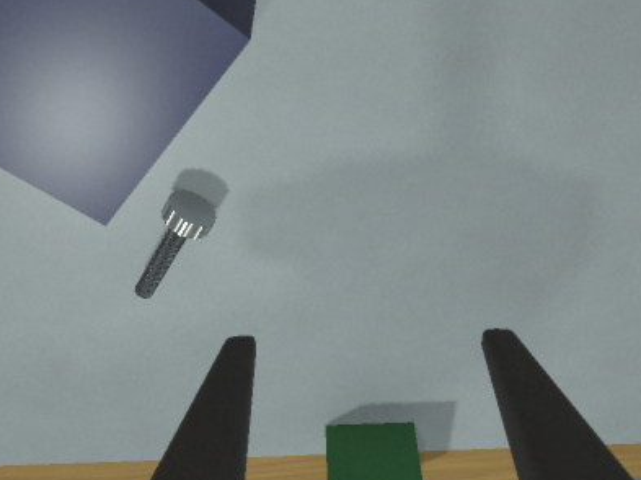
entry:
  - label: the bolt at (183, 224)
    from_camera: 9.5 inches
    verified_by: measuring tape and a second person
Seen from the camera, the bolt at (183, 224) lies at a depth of 9.5 inches.
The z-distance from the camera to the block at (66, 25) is 5.7 inches.
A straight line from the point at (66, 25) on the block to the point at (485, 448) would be 12.1 inches long.
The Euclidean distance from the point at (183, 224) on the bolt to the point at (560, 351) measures 7.4 inches.
